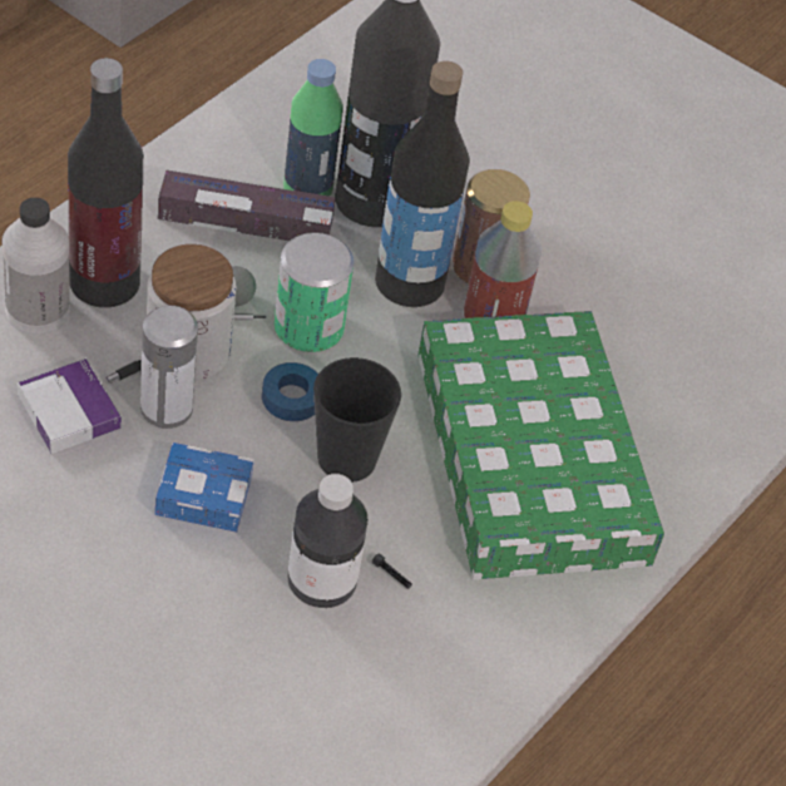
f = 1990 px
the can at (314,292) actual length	0.13 m
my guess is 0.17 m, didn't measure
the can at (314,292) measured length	0.13 m
